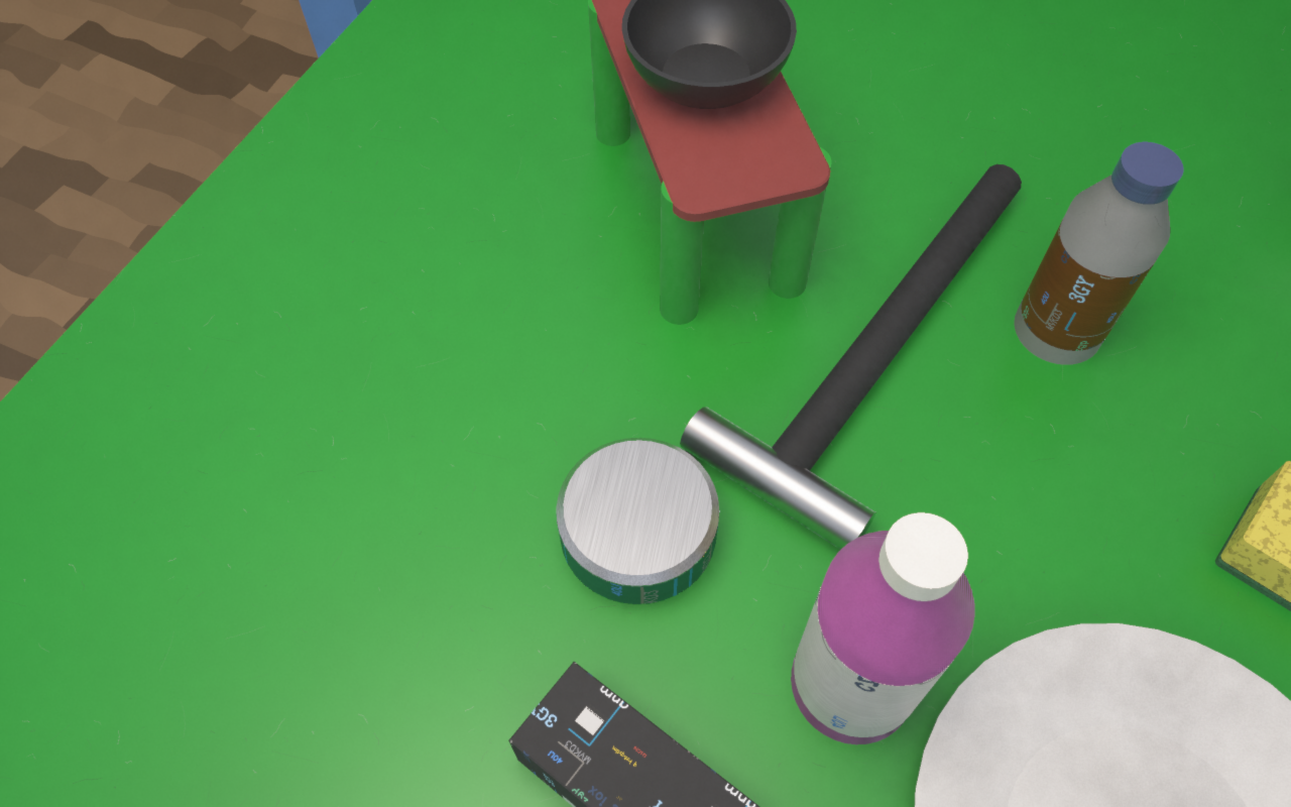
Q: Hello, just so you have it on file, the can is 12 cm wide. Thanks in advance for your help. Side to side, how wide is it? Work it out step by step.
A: True size = 12.0 cm (from the question)
There's nothing to calculate: the width is 12.0 cm.
